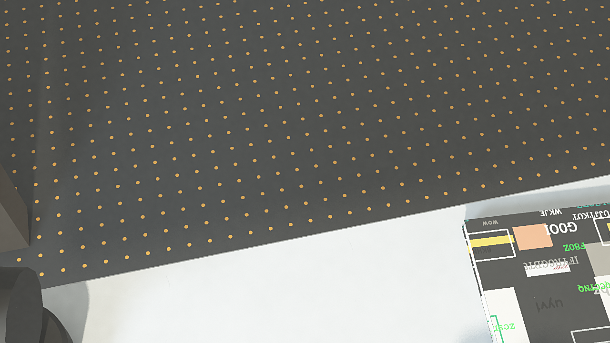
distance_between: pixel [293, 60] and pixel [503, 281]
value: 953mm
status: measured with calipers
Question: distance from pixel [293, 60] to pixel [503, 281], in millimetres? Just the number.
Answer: 953

